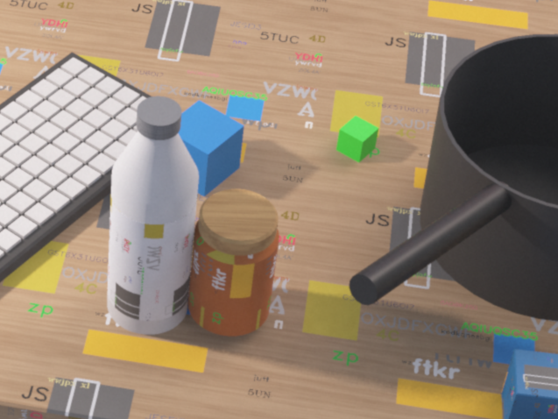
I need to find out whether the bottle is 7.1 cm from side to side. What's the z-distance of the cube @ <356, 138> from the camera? roughly 136.1 cm
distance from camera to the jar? roughly 117.9 cm
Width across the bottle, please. roughly 5.8 cm
